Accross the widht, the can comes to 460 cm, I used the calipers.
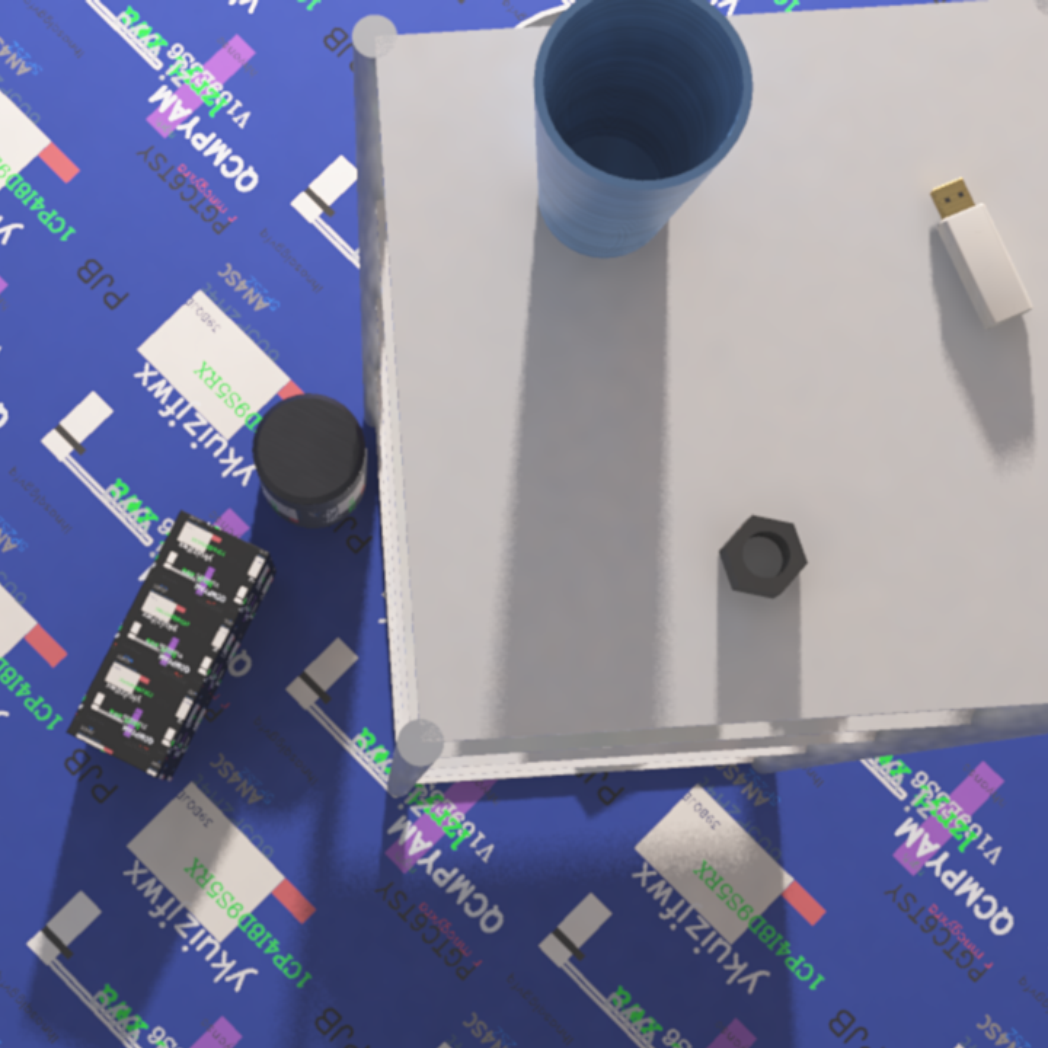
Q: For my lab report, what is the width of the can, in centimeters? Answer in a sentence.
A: I think there's been a mix-up: it looks like 7.2 cm, not 460 cm.
